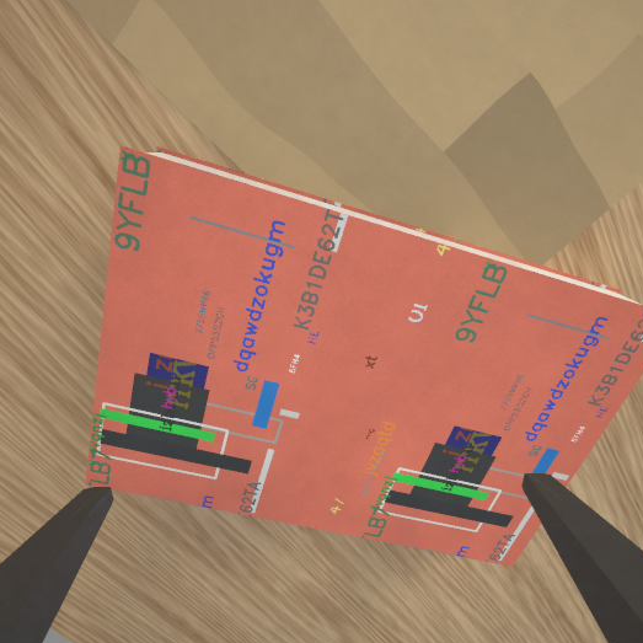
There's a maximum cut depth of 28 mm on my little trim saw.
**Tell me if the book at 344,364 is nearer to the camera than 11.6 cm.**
no

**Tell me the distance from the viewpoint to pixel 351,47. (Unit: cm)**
That's 14 cm.

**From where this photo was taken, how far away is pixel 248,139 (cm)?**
Roughly 15 cm from the viewpoint.

